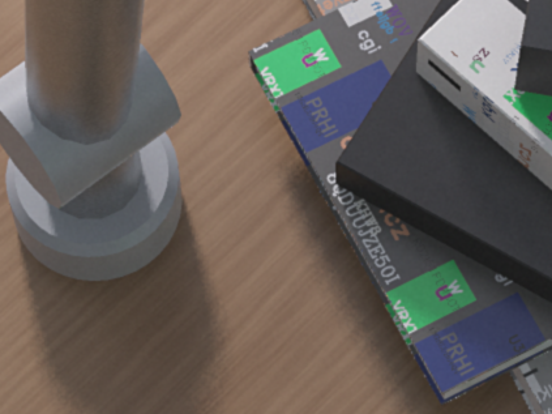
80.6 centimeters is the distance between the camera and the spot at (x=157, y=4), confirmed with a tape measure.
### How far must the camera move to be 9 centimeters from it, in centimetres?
71.6

